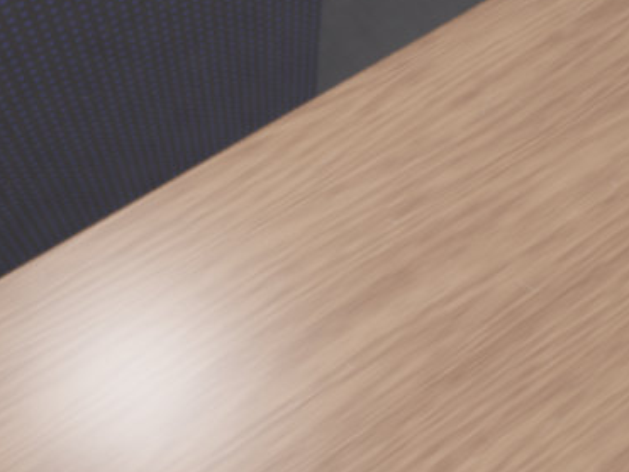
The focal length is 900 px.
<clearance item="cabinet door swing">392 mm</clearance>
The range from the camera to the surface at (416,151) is 440 mm.
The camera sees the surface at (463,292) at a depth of 411 mm.
